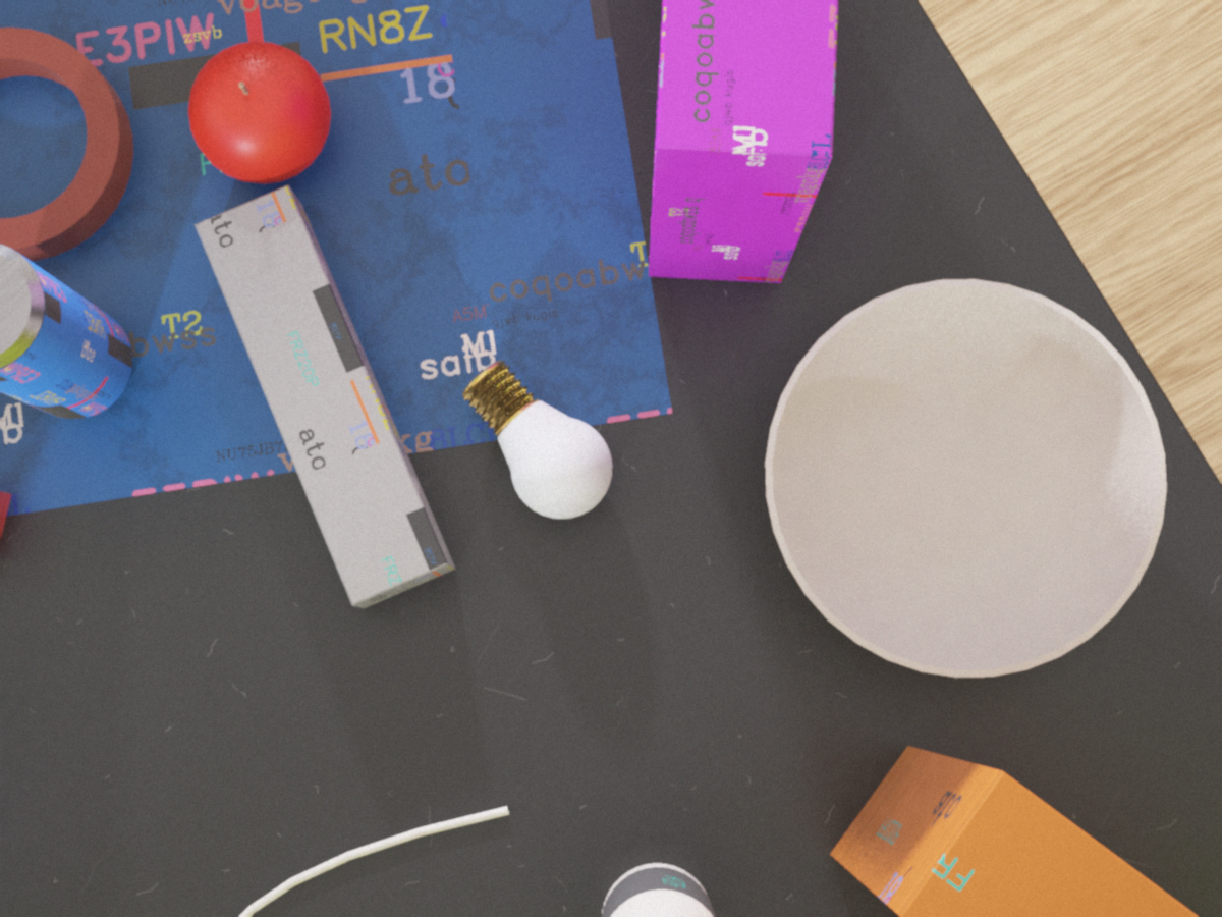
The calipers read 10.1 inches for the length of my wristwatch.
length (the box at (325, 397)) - 7.4 inches
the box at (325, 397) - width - 1.9 inches
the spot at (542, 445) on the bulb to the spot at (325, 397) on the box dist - 3.9 inches
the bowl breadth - 6.8 inches
